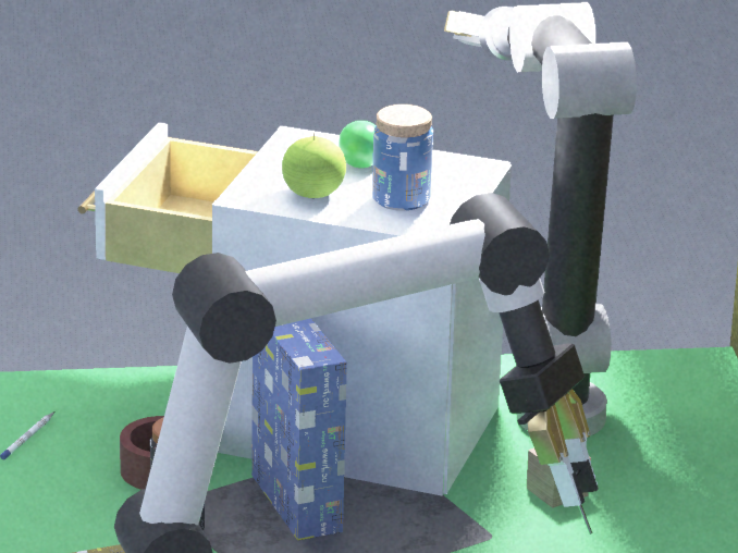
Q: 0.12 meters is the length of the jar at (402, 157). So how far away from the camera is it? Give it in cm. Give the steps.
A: True span = 12.0 cm (given)
Edge pixels: (400, 210), (404, 105)
Span in the image = √((404 - 400)² + (210 - 105)²) = 105 px
Focal length ≈ 2980 px
Distance from the camera = focal length × true span / span in the image = 2980 × 12.0 / 105 = 340.6 cm
